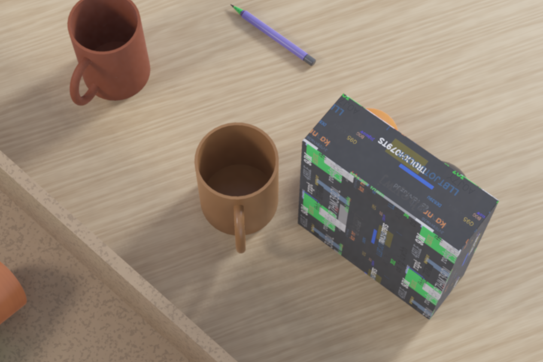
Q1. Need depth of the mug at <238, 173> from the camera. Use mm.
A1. 1250 mm

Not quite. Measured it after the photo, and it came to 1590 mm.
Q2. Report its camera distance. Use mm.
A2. 1590 mm

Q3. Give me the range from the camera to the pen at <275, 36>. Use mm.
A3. 1667 mm

